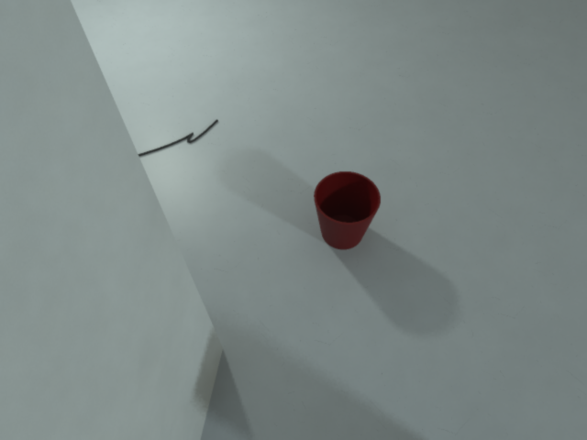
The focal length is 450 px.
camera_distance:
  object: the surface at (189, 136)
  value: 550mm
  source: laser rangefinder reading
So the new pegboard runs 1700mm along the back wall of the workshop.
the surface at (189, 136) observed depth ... 550mm
